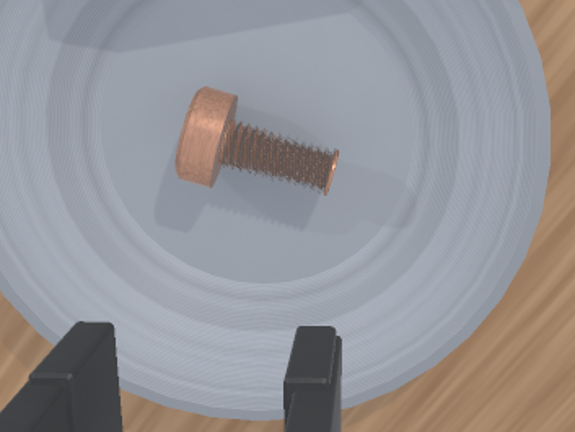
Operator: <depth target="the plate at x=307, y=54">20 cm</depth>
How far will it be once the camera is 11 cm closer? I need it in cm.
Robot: 9 cm
